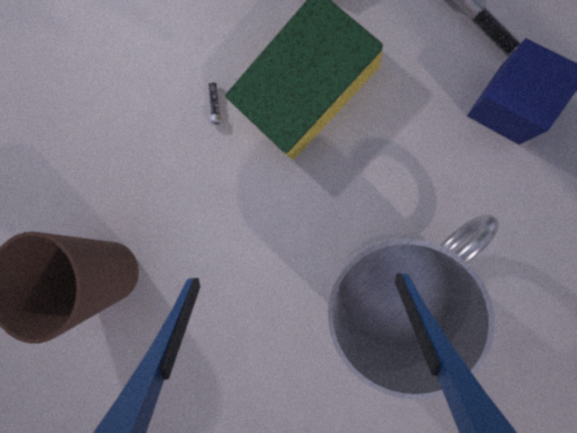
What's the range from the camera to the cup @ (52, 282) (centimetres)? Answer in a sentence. Its depth is about 31.1 cm.
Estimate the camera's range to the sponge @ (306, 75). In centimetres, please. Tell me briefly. Approximately 27.1 cm.
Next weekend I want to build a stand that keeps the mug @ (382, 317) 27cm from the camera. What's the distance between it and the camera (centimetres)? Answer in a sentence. I'd estimate 28.8 cm.
